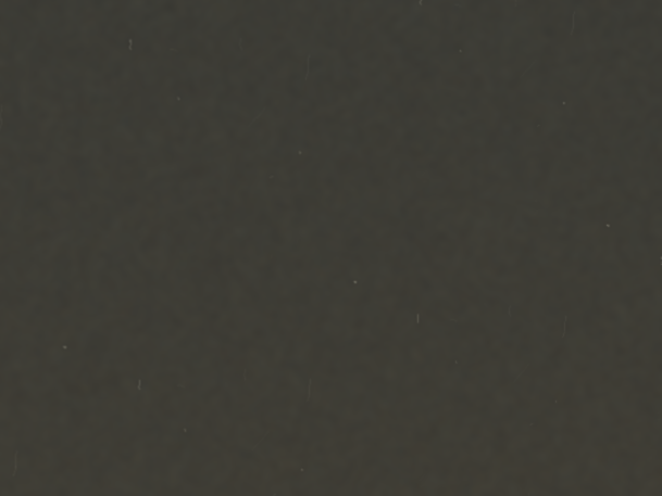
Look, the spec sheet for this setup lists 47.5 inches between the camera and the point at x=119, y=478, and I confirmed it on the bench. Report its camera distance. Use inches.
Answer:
I'll go with the given 47.5 inches.
